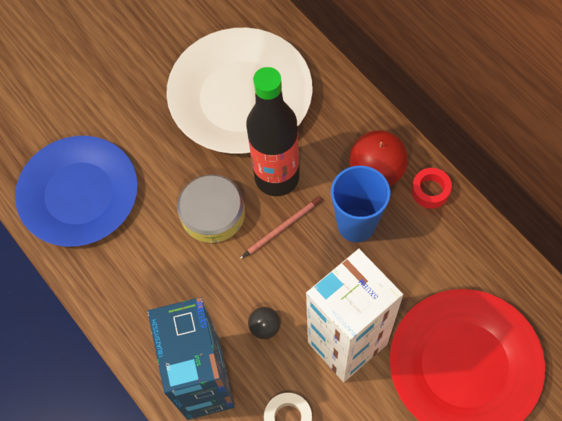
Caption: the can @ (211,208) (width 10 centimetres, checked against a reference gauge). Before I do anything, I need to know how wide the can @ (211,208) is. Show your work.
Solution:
Actual size = 10.0 cm (from the question)
Answer: 10.0 cm
